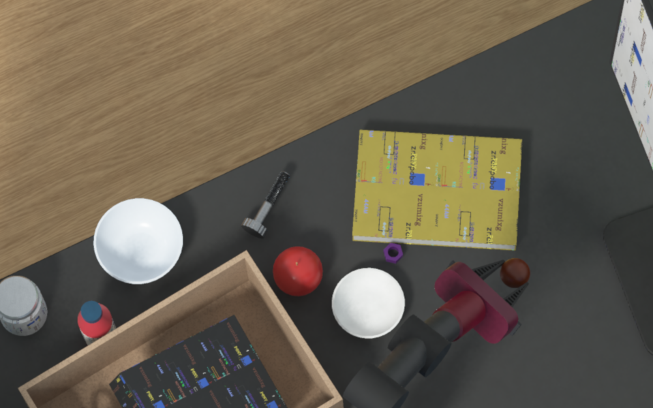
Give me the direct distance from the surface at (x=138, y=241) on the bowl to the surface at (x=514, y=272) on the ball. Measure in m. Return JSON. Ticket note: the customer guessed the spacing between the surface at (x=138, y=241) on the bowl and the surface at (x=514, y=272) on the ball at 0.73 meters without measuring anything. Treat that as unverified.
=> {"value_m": 0.59}
